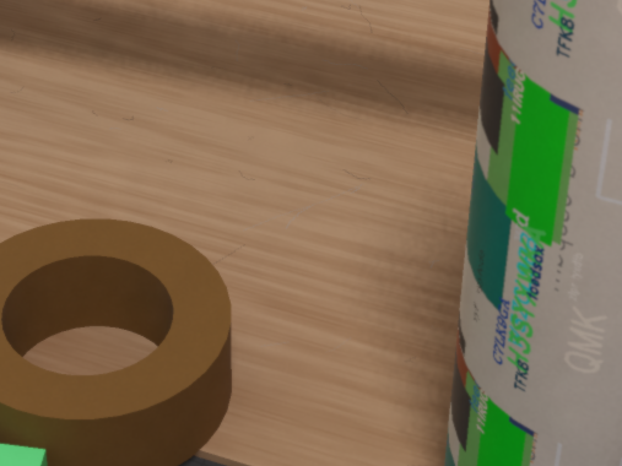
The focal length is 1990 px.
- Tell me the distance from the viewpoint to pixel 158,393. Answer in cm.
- 35.4 centimeters
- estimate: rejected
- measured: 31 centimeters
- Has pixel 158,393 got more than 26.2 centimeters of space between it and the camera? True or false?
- True
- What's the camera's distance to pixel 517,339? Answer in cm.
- 26.7 centimeters
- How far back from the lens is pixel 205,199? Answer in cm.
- 37 centimeters
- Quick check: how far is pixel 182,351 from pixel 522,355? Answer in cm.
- 6.9 centimeters
